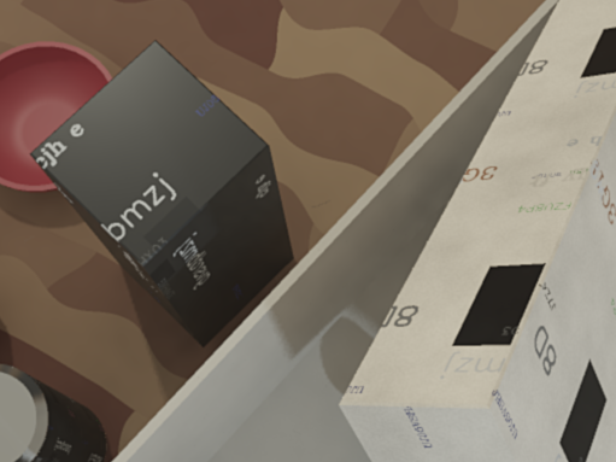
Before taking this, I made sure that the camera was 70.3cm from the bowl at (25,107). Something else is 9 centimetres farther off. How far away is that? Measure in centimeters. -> 79.3 centimetres
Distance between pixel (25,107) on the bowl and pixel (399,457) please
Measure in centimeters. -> 42 centimetres
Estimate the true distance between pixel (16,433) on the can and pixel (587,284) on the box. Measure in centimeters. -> 26.8 centimetres
